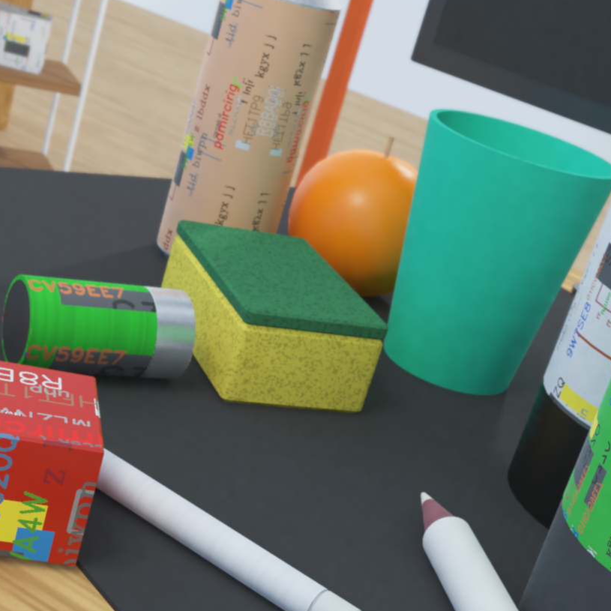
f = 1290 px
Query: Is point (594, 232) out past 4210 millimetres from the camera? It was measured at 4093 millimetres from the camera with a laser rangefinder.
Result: nope
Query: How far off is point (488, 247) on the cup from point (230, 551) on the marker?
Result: I get 197 millimetres.
